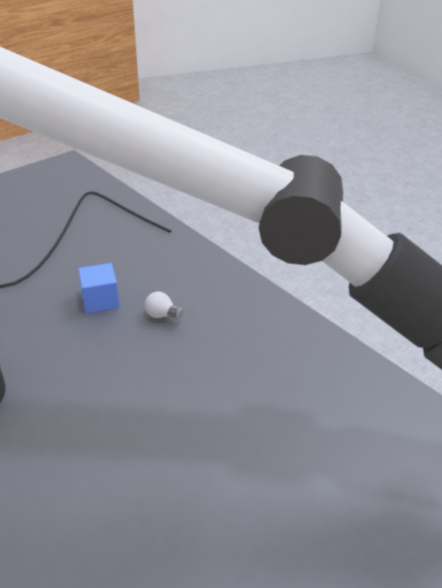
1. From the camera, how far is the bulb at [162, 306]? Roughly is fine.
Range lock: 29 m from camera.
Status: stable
About 29 inches, going by the photo. Is 29 m a typo?
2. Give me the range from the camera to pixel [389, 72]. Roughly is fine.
149 inches.
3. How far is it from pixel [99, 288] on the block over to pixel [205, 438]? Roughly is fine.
9 inches.
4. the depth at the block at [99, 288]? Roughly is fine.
29 inches.
